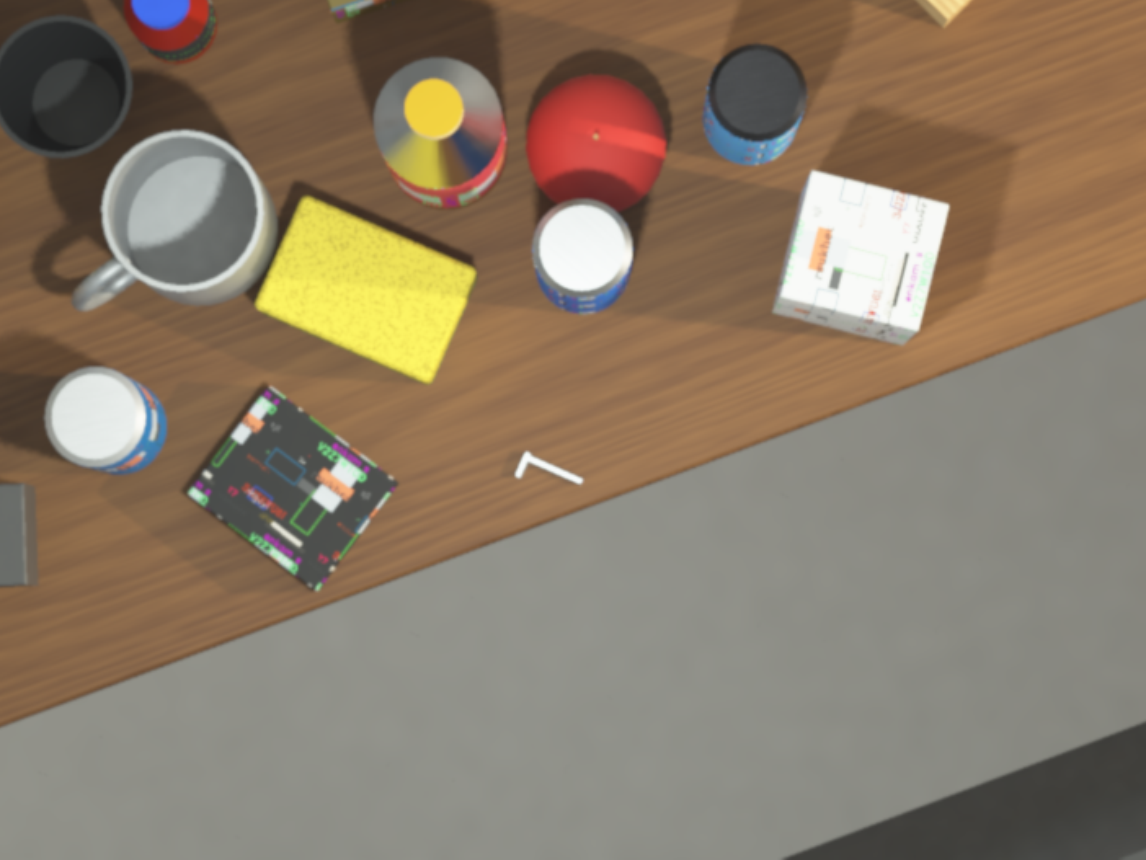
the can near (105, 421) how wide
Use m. 0.05 metres
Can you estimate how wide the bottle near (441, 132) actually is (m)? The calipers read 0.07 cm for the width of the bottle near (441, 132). About 0.07 metres, going by the photo. Is 0.07 cm a typo?
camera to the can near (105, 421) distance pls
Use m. 2.5 metres
